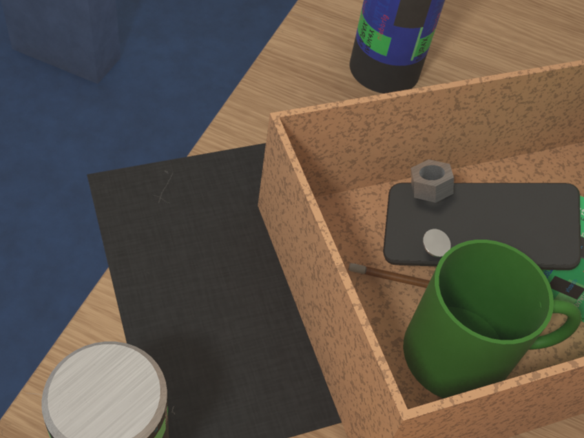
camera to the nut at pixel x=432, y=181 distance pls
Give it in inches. 24.8
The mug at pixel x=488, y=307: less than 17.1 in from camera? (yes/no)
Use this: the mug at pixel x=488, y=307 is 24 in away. no
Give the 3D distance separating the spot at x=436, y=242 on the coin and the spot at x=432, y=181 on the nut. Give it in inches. 1.9
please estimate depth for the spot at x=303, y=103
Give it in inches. 29.6
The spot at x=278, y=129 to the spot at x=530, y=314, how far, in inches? 8.9
